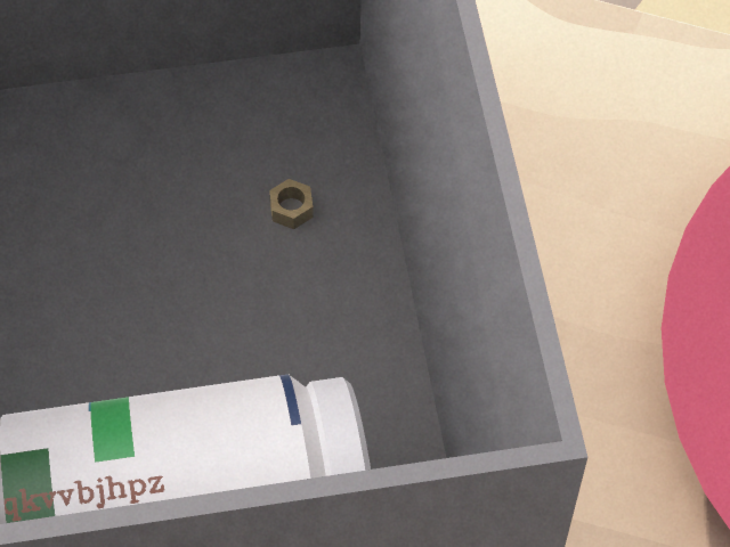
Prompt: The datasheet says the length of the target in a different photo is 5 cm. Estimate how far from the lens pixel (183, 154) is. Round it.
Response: 83 cm.

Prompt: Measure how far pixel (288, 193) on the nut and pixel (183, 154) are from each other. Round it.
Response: 5 cm.

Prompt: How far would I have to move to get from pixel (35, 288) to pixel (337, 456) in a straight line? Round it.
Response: 18 cm.

